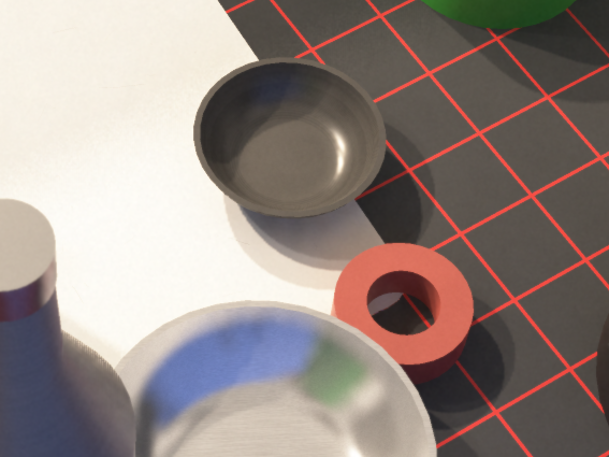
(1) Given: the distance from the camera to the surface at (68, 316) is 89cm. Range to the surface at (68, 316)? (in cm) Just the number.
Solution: 89
